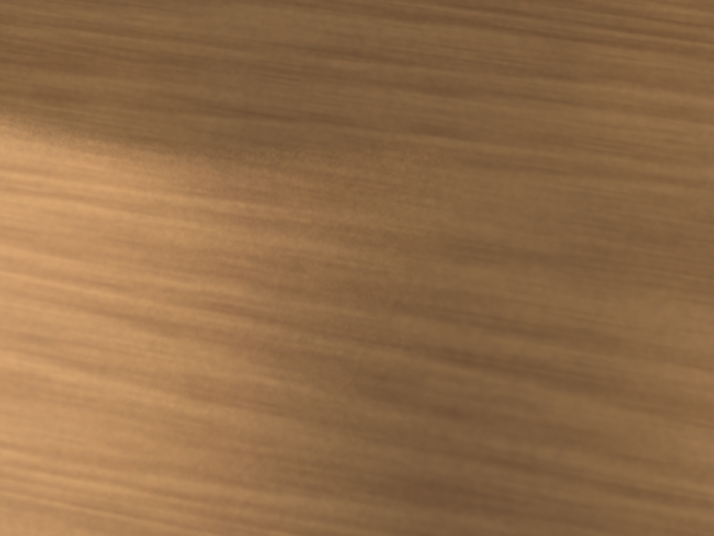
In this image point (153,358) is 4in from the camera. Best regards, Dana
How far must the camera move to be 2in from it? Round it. 2in
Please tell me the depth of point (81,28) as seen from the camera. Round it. approximately 5in
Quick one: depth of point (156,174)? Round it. approximately 4in
